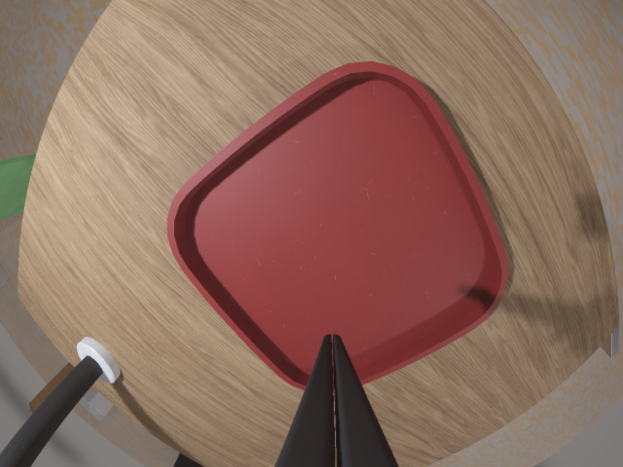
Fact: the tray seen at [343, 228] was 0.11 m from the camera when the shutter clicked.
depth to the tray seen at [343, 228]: 0.11 m
